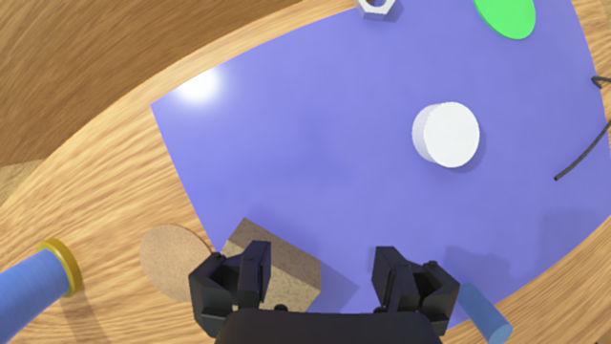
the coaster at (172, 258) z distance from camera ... 27.3 cm
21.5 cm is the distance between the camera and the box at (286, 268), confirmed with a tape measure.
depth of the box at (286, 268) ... 21.5 cm
